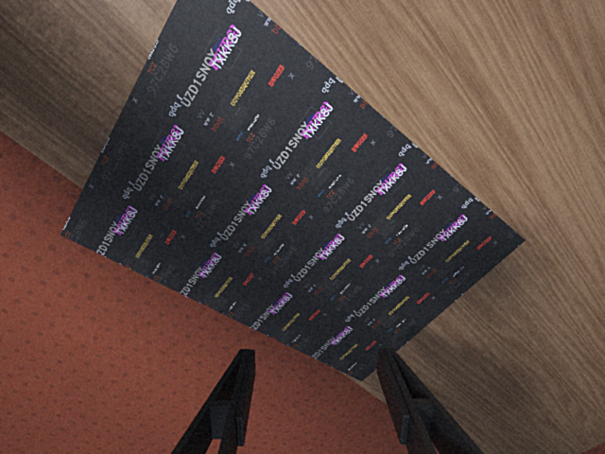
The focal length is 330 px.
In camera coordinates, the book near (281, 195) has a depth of 19 centimeters.
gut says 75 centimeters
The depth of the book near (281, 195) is 19 centimeters.
